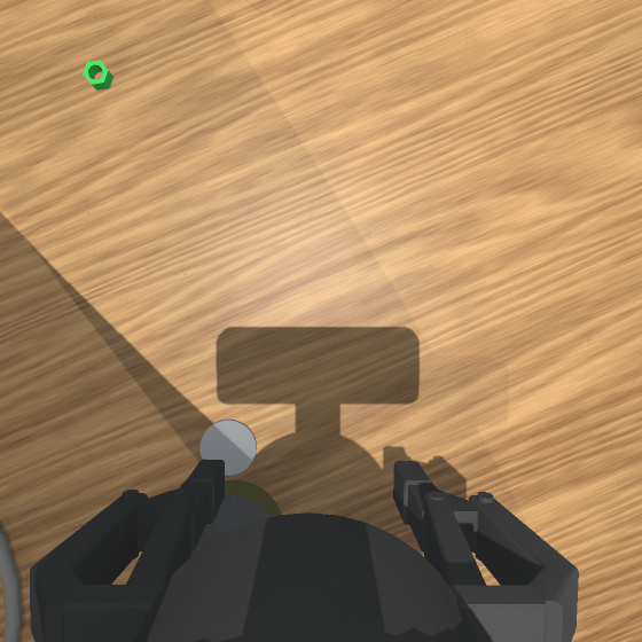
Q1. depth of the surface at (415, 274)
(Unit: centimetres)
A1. In camera coordinates, the surface at (415, 274) has a depth of 18.9 cm.

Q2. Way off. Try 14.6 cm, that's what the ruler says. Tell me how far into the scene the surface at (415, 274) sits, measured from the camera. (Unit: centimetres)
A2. In camera coordinates, the surface at (415, 274) has a depth of 14.6 cm.

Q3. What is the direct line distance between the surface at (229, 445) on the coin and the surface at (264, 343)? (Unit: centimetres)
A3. The segment joining the surface at (229, 445) on the coin and the surface at (264, 343) has a length of 3.8 cm.

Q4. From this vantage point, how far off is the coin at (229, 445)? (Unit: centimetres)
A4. The range from the camera to the coin at (229, 445) is 14.5 cm.

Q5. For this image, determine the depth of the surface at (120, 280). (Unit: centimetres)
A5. In camera coordinates, the surface at (120, 280) has a depth of 14.4 cm.

